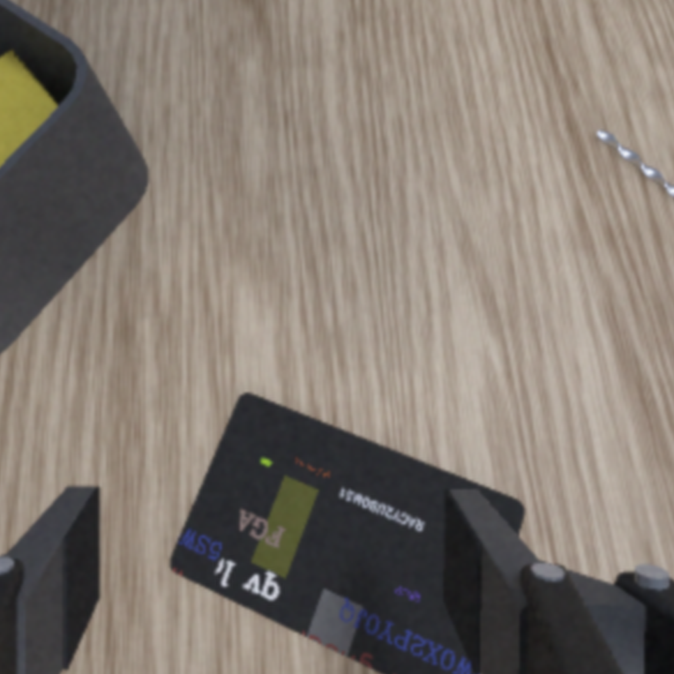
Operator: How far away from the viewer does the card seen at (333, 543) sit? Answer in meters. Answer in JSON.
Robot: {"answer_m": 0.222}
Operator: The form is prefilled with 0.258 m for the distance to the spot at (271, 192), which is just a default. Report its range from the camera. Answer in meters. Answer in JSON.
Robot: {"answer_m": 0.254}
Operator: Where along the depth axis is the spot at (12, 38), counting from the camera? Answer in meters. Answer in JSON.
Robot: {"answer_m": 0.233}
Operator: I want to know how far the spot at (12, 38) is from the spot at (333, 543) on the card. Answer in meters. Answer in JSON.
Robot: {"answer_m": 0.186}
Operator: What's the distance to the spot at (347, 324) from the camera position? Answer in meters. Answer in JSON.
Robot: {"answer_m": 0.24}
